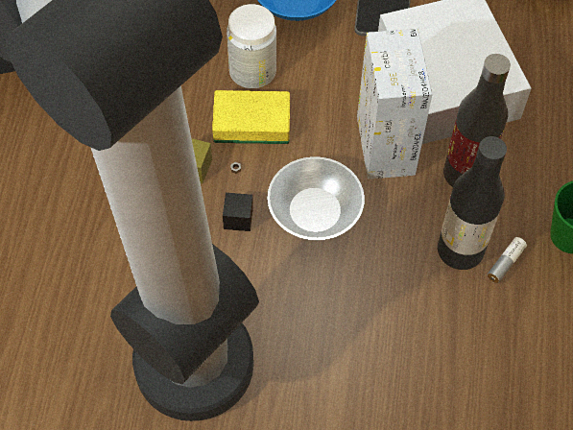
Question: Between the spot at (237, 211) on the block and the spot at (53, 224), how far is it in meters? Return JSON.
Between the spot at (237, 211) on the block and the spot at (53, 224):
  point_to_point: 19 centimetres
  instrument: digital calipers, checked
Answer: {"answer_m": 0.19}

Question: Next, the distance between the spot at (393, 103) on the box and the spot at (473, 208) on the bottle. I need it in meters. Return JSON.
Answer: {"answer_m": 0.13}

